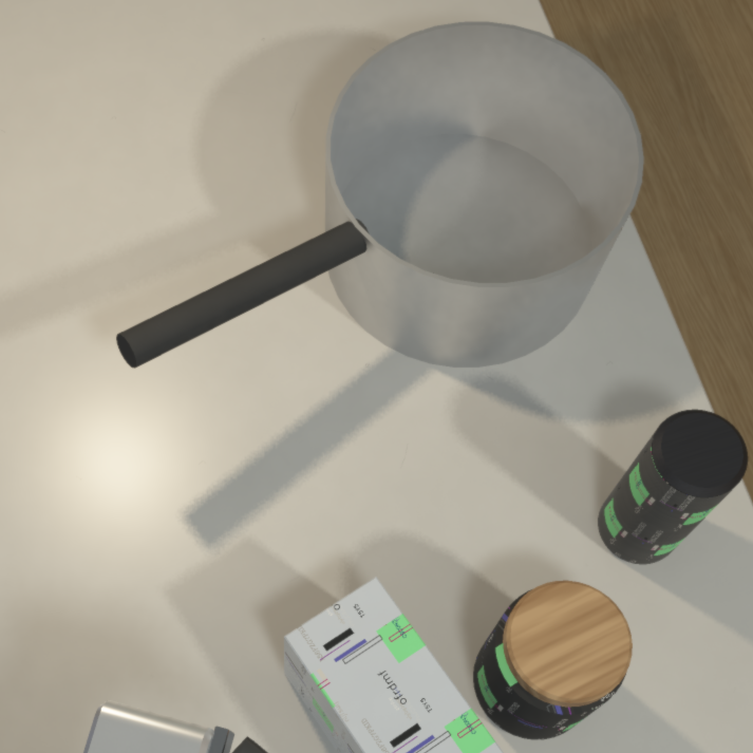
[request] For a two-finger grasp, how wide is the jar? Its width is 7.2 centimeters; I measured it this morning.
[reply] 7.2 centimeters
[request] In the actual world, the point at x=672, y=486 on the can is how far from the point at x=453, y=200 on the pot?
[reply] Roughly 31 centimeters
